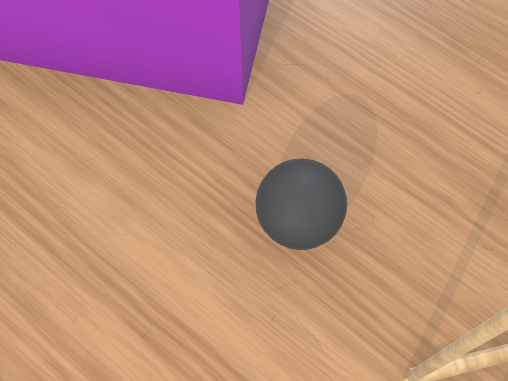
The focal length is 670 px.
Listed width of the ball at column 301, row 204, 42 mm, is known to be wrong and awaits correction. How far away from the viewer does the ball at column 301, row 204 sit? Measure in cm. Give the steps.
Actual size ≈ 3.9 cm
Edge pixels: (255, 204), (347, 204)
Size in pixels = 347 - 255 = 92 px
Distance from the camera = focal length * actual size / size in pixels = 670 * 3.9 / 92 = 28.4 cm
